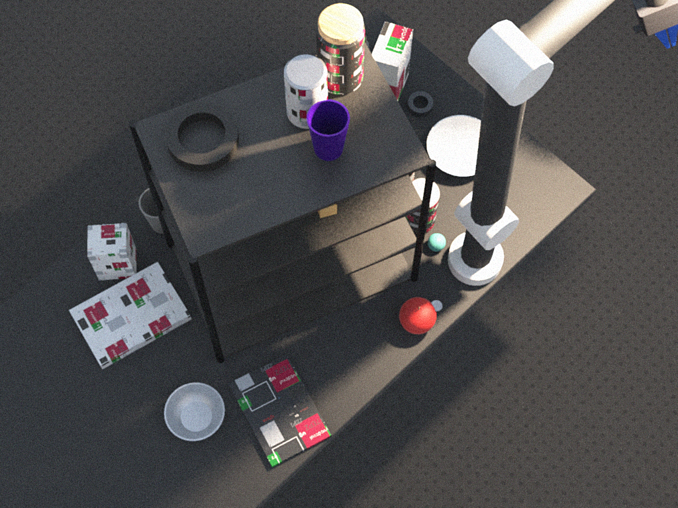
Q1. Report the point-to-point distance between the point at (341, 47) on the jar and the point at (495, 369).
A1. About 1.46 metres, straight-line.

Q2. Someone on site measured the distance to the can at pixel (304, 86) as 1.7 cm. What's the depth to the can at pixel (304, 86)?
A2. I think there's been a mix-up: it looks like 1.72 metres, not 1.7 cm.

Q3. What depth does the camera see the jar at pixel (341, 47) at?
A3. About 1.73 metres.

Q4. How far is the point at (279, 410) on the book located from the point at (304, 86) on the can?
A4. Around 0.67 metres.

